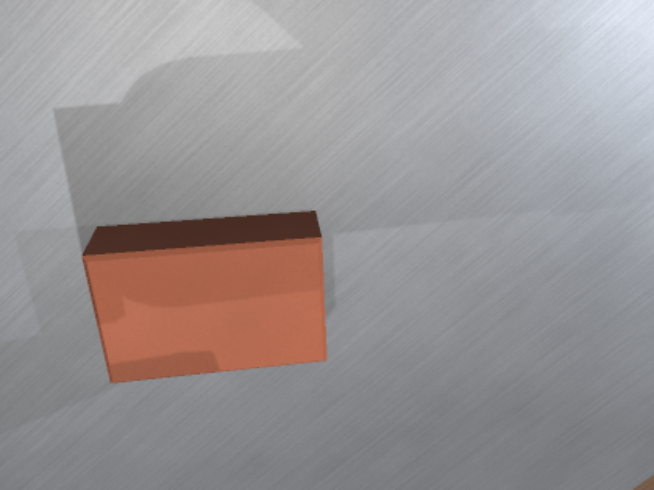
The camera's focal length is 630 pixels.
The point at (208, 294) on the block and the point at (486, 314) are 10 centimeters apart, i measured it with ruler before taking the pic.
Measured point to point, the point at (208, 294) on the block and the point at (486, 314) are 10 centimeters apart.
